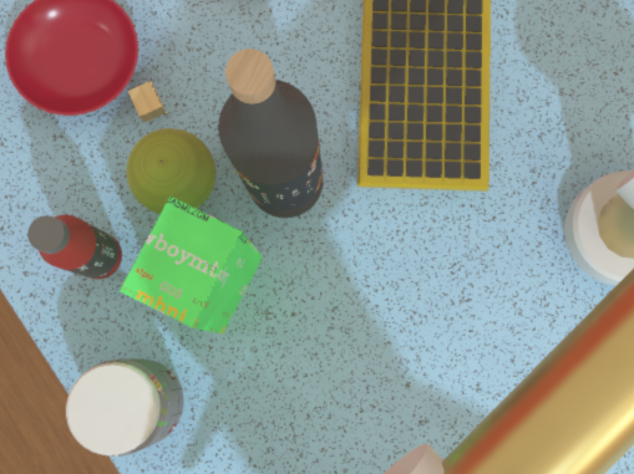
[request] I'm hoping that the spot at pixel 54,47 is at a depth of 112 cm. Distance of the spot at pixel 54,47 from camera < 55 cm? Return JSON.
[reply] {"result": false}
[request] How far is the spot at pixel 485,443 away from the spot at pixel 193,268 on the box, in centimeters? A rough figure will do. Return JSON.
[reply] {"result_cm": 30}
